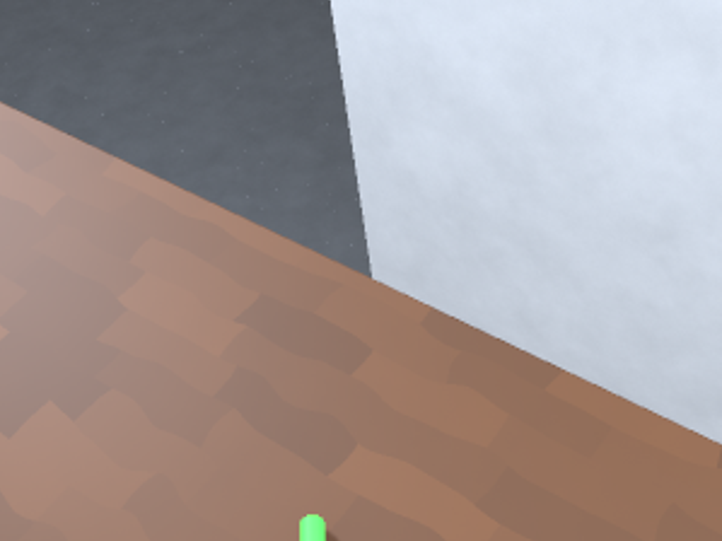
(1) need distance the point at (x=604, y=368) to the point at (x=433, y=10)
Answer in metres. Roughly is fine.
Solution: Roughly 0.41 metres.
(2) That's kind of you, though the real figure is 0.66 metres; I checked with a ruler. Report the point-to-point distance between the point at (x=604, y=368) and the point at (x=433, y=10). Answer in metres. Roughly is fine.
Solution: 0.66 metres.
